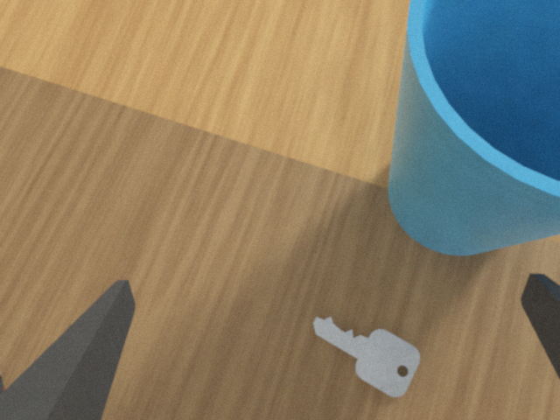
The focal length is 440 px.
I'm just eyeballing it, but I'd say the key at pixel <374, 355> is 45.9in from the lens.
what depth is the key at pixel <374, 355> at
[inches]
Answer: Roughly 6.4in from the viewpoint.
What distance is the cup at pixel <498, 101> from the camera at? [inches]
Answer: Close to 6.4in.
